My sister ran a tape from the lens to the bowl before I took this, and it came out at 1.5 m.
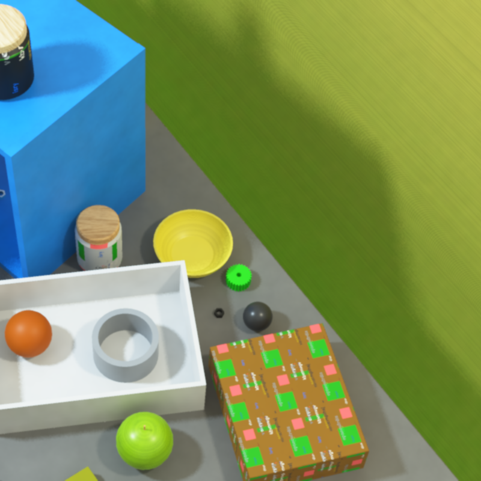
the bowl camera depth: 1.5 m
